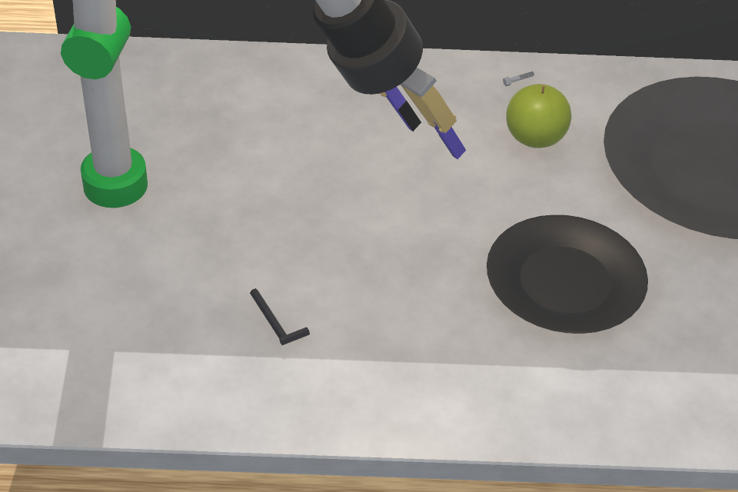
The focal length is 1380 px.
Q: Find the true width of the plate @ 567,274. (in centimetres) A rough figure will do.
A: 16
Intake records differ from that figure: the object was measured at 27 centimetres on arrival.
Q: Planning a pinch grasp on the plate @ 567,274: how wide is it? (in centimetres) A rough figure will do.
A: 27
